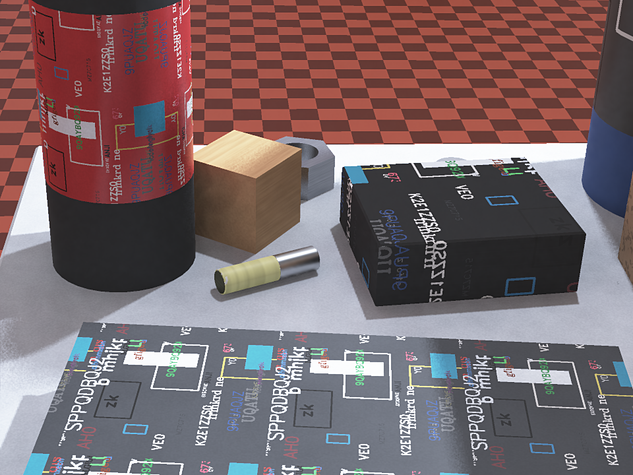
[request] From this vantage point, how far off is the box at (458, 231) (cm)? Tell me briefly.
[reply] The depth of the box at (458, 231) is 46.1 centimeters.
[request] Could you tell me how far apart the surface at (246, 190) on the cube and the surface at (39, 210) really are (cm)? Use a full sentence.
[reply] The direct distance between the surface at (246, 190) on the cube and the surface at (39, 210) works out to 10.5 centimeters.
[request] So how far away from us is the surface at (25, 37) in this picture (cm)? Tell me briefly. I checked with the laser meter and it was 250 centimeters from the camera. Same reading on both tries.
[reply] The scene depth at the surface at (25, 37) is 250 centimeters.
